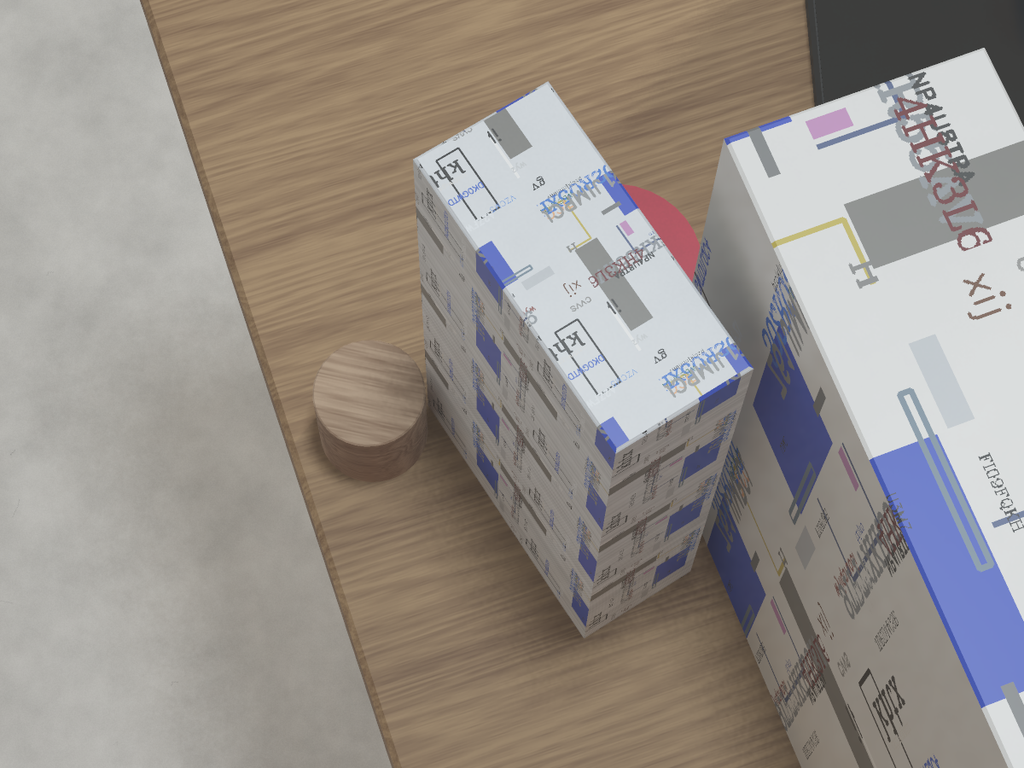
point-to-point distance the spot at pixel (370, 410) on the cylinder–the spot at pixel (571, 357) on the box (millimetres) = 157
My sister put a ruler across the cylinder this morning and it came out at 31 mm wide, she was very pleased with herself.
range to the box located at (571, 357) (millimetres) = 554
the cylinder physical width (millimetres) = 31
